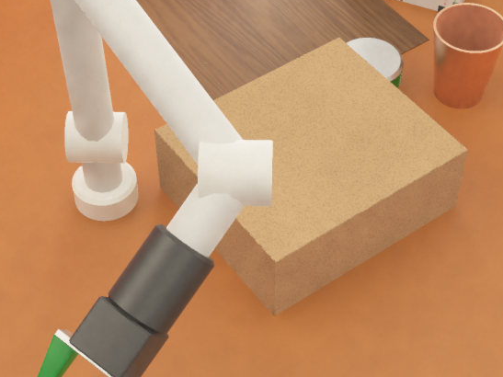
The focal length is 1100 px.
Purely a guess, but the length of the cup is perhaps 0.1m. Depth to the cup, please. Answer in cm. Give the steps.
Actual size ≈ 12.4 cm
Edges: (470, 3), (470, 107)
Apparent size = 107 − 3 = 104 px
Depth = focal length × actual size ÷ apparent size = 1100 × 12.4 ÷ 104 = 131.2 cm
